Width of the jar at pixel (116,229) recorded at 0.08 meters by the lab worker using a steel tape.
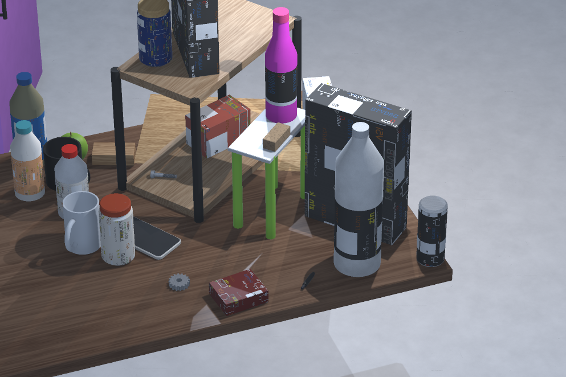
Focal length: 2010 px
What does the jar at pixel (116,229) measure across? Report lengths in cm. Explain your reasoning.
Actual size = 8.0 cm (your figure)
So the width is 8.0 cm.
